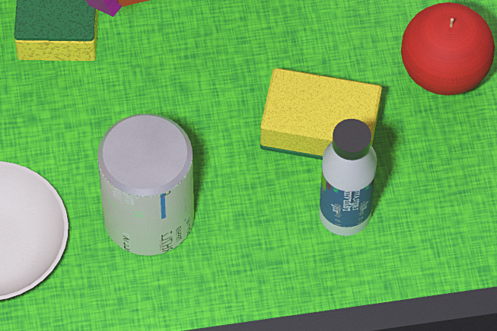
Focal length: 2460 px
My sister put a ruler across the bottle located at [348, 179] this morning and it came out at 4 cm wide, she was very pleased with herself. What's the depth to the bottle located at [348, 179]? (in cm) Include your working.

True size ≈ 4.0 cm (given)
Edges: (321, 175), (374, 179)
Apparent size = sqrt((374 - 321)^2 + (179 - 175)^2) = 53 px
Depth = focal length * true size / apparent size = 2460 * 4.0 / 53 = 185.7 cm
